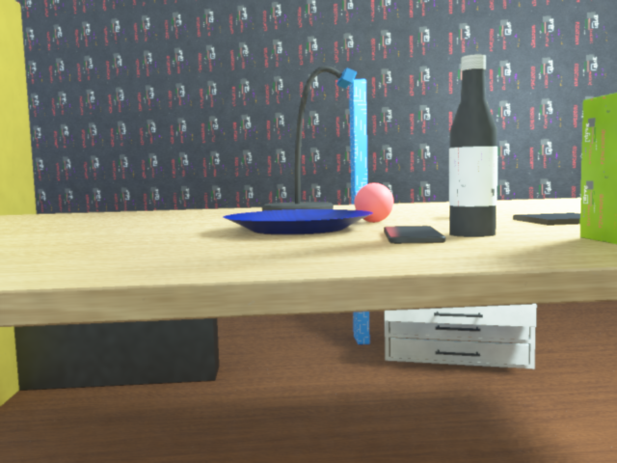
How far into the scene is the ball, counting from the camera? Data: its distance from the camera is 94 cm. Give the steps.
Distance ≈ 94.0 cm (from the question)
So the depth is 94.0 cm.
